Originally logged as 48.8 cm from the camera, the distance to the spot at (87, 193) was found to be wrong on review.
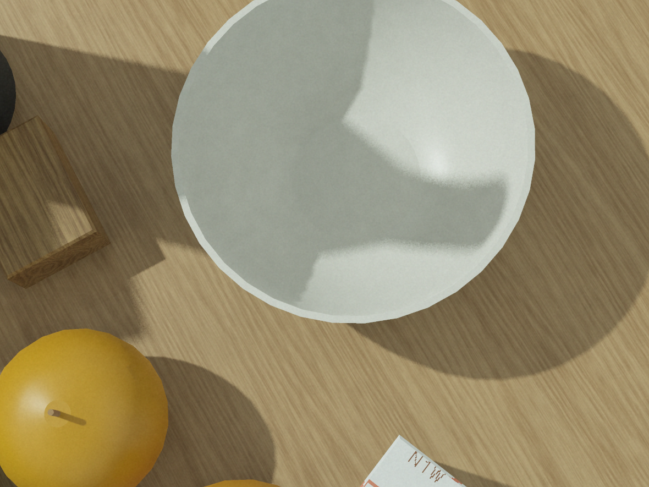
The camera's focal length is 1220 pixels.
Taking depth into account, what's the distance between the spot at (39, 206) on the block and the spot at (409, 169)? 16.9 cm
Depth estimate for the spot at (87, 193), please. 57.9 cm
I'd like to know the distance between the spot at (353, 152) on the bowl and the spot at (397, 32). 5.9 cm
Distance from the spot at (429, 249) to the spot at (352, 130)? 6.9 cm
